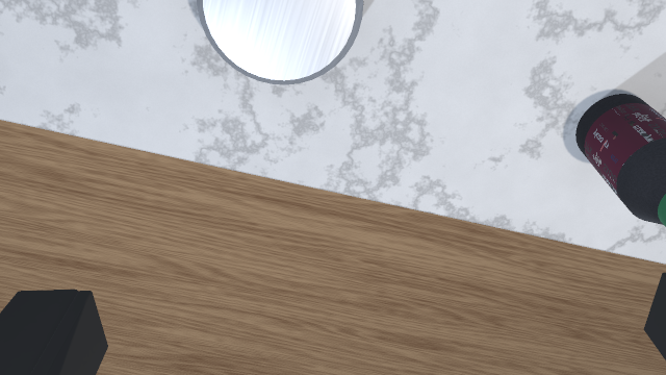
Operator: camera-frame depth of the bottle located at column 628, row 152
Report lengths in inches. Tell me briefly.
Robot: Roughly 11.7 in from the viewpoint.
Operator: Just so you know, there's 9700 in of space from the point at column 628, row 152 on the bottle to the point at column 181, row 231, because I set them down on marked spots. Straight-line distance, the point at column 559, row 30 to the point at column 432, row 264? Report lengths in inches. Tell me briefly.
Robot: Somewhere around 40.4 in.
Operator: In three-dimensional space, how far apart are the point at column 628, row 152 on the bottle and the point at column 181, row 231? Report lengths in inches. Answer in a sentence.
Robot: 9700 in can't be right. It looks like about 43.2 in.
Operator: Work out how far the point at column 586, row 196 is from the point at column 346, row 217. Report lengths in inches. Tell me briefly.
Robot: Approximately 34.6 in.
